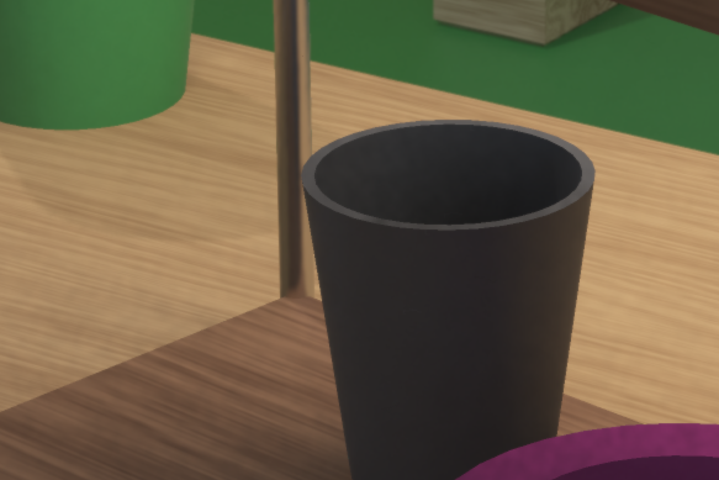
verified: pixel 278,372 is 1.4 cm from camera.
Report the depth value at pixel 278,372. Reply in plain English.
I think there's been a mix-up: it looks like 1.39 m, not 1.4 cm.

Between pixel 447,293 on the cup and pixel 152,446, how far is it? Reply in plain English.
They're about 0.1 m apart.

